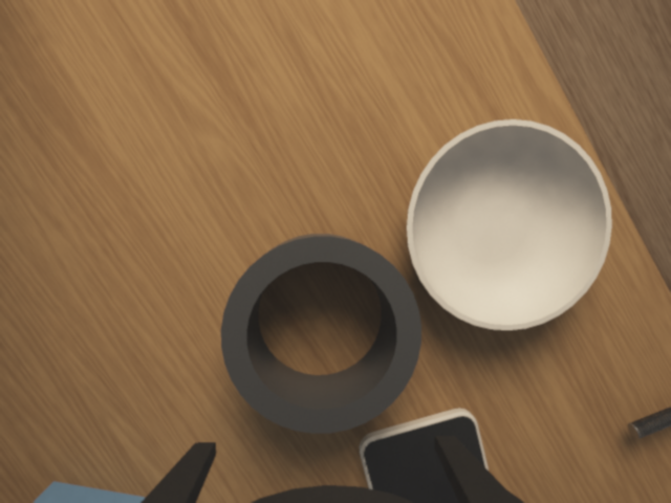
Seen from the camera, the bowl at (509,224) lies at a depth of 0.258 m.
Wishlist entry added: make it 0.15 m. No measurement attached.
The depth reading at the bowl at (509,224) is 0.258 m.
